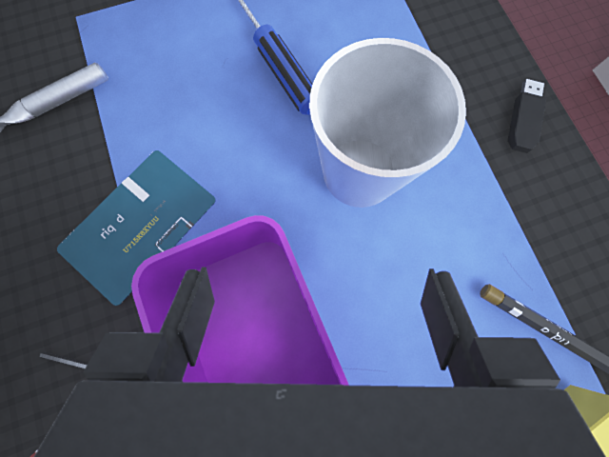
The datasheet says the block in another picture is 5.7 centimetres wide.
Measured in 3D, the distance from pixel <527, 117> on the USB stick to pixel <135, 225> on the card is 25.7 centimetres.
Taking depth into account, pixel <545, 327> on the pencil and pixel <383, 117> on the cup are 14.8 centimetres apart.
